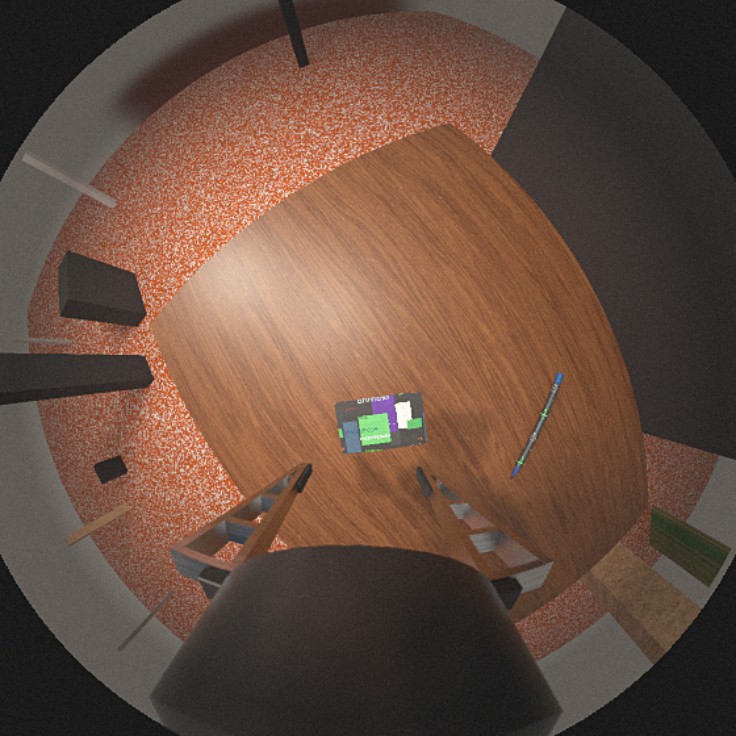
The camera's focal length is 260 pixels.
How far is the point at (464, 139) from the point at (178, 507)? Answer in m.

Estimated: 2.225 meters.

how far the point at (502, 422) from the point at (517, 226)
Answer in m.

Roughly 0.228 meters in a straight line.

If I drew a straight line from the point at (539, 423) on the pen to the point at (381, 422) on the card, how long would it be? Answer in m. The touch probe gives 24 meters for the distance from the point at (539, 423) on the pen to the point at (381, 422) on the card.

About 0.175 meters, going by the photo. Is 24 meters a typo?

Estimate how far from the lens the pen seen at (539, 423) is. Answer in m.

Estimated at 0.233 meters.

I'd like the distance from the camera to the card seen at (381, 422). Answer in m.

0.247 meters from the camera.

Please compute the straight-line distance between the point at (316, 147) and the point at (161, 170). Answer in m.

Just about 1.541 meters.

